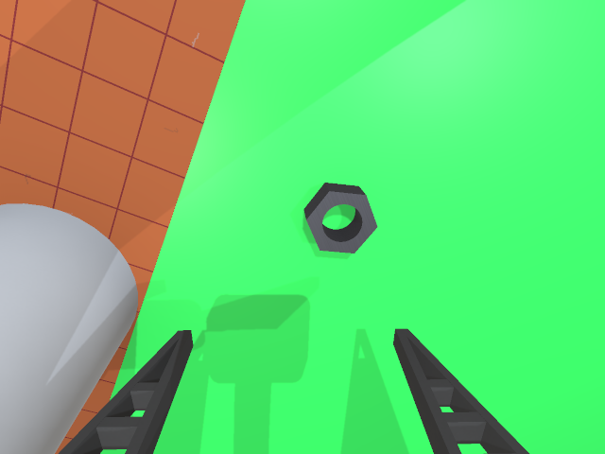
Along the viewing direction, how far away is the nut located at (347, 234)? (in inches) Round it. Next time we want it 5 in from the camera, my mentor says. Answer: 6 in
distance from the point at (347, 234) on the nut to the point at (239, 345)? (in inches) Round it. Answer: 3 in
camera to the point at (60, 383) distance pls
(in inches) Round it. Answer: 4 in
